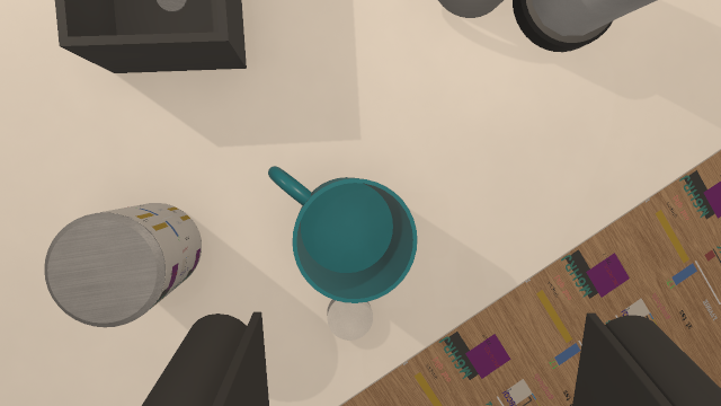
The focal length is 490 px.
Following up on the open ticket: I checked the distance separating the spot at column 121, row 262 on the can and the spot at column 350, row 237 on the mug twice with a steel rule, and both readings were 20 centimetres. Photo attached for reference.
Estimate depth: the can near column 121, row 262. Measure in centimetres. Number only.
32.9

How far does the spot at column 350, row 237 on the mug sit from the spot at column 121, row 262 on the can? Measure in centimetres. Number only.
20

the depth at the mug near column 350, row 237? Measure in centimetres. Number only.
45.7

